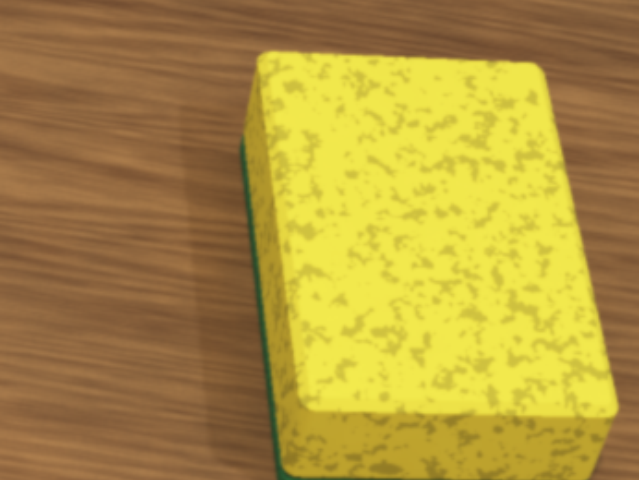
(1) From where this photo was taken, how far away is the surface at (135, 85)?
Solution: 64.6 centimetres
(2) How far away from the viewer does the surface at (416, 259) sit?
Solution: 57.7 centimetres
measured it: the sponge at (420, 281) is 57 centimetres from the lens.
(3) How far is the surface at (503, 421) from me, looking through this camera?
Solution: 55.3 centimetres
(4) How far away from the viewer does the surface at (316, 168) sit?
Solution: 58.8 centimetres
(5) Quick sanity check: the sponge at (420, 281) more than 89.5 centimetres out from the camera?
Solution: no
